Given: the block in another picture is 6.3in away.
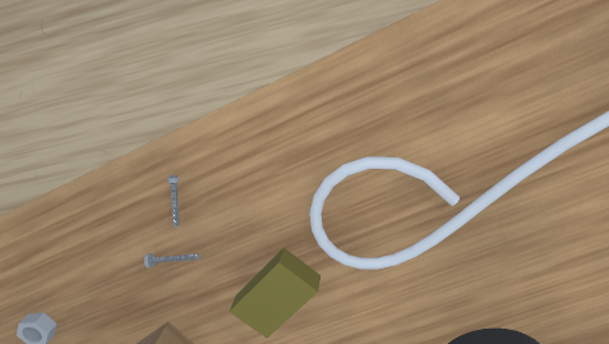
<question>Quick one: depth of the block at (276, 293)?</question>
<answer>Maybe 9.1in.</answer>
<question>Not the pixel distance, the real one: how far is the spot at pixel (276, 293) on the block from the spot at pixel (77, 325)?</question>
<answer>Roughly 4.9in in a straight line.</answer>
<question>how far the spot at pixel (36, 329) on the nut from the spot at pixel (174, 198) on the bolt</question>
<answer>Close to 5in.</answer>
